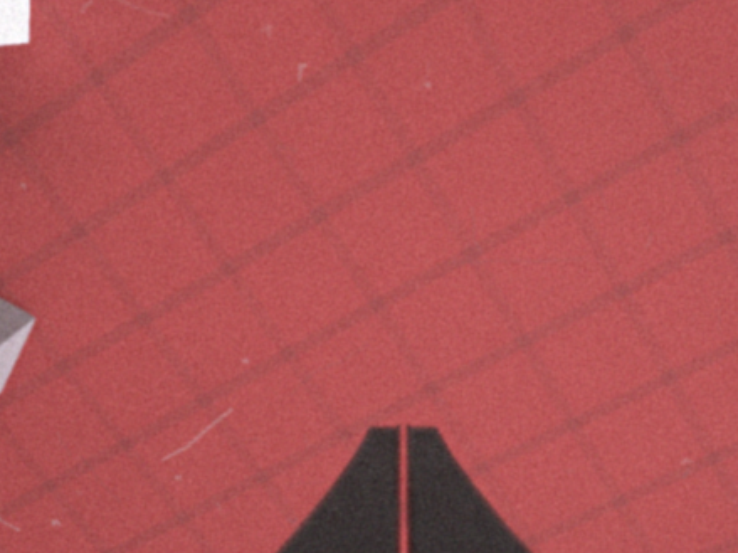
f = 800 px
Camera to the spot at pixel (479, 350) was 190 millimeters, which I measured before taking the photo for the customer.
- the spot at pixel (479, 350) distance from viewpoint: 190 millimeters
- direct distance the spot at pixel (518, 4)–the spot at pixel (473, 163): 34 millimeters
